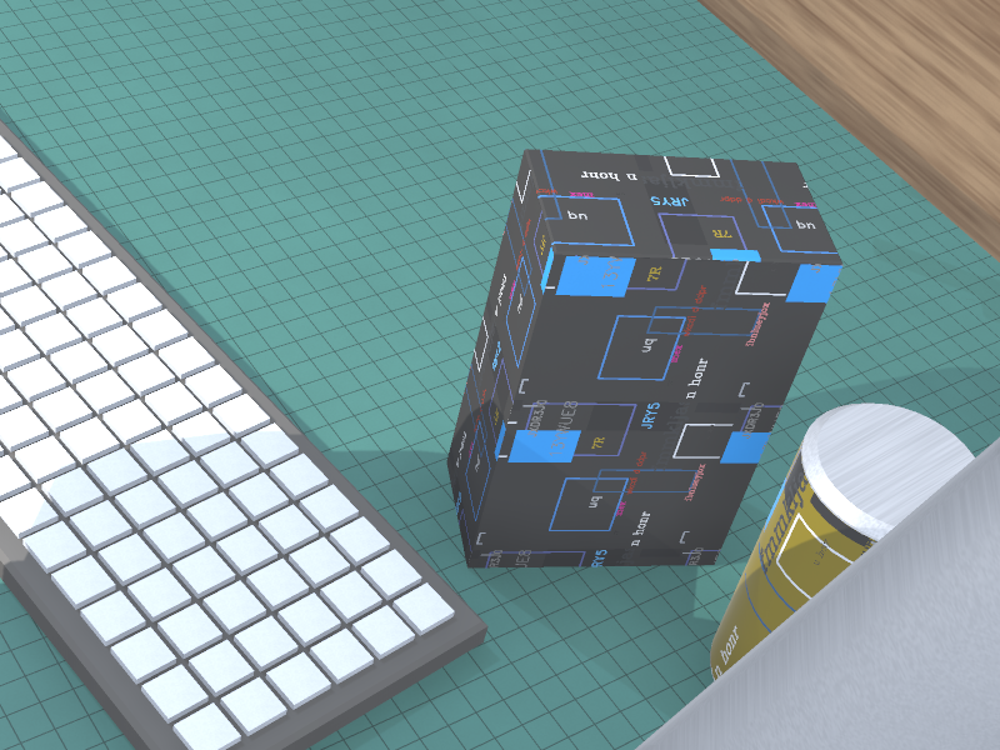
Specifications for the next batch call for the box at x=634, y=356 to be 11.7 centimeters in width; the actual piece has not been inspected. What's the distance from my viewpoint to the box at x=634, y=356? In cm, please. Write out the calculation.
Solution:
Real size ≈ 11.5 cm
Edges: (480, 327), (783, 402)
Apparent size = √((783 - 480)² + (402 - 327)²) = 312 px
Focal length ≈ 1730 px
Depth = focal length · real size / apparent size = 1730 · 11.5 / 312 = 63.8 cm
